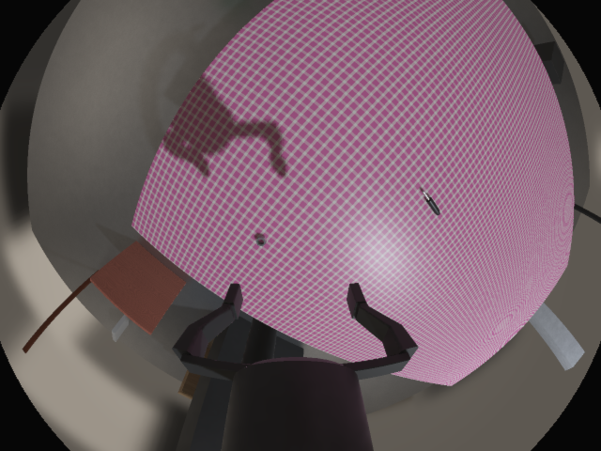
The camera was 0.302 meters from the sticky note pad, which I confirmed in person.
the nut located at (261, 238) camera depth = 0.269 meters.
